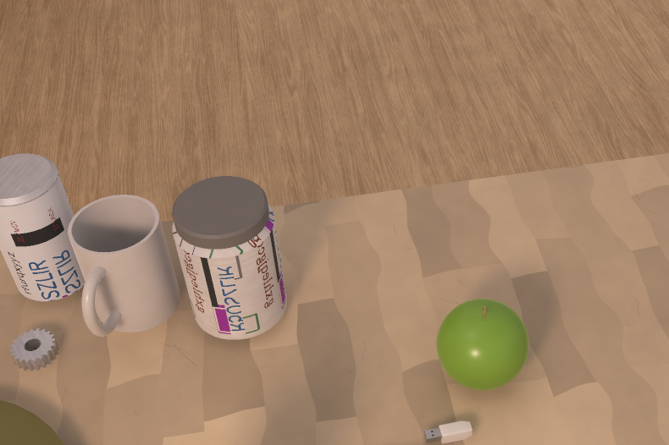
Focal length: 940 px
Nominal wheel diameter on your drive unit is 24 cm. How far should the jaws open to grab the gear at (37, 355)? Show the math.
Distance from the camera ≈ 78.1 cm
Edges: (13, 357), (55, 341)
Apparent size = √((55 - 13)² + (357 - 341)²) = 45 px
Real size = distance from the camera · apparent size / focal length = 78.1 · 45 / 940 = 3.7 cm
